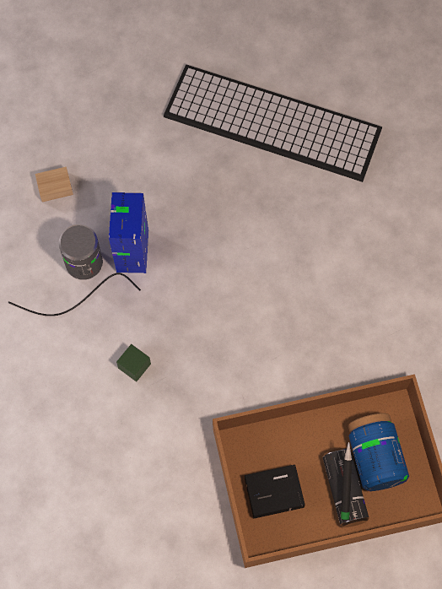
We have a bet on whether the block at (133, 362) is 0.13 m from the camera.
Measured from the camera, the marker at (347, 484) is 2.04 m away.
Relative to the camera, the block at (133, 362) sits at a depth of 2.17 m.
